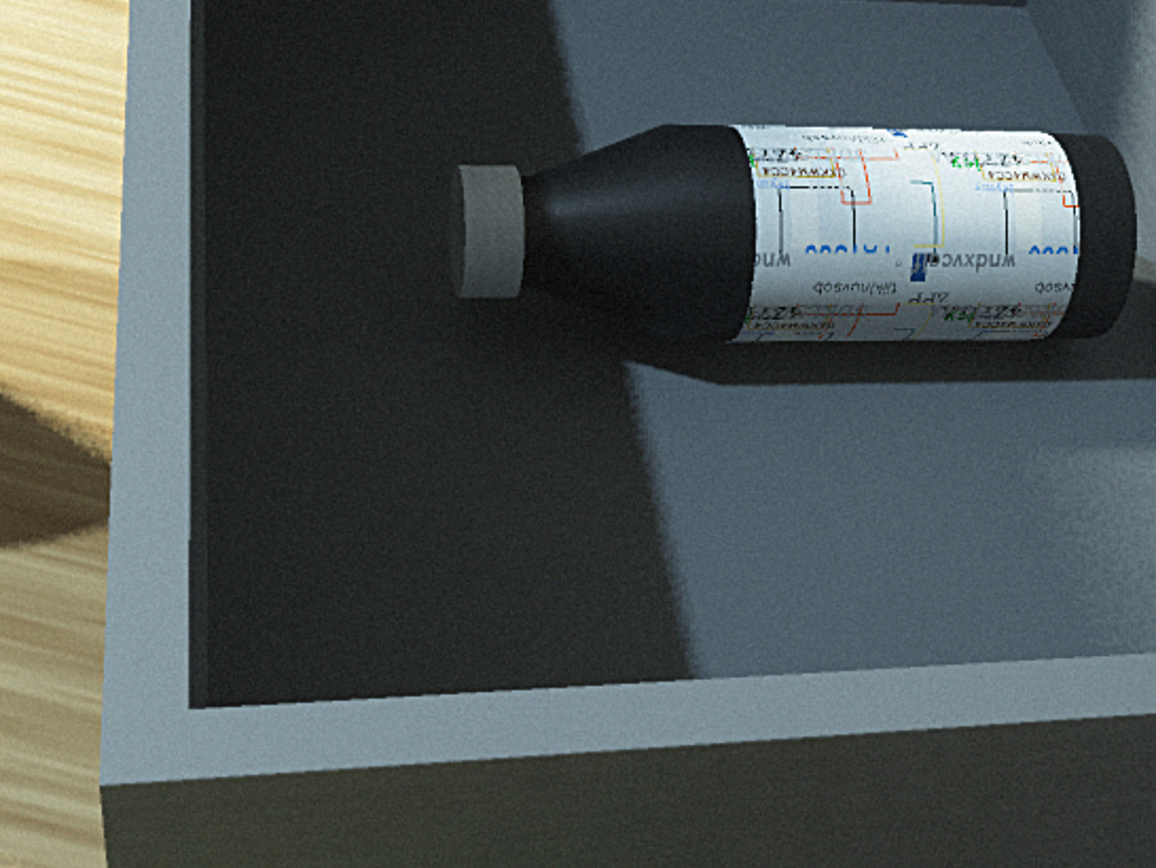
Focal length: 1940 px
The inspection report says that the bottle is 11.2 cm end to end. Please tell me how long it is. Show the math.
Physical size ≈ 11.2 cm (given)
So the length is 11.2 cm.
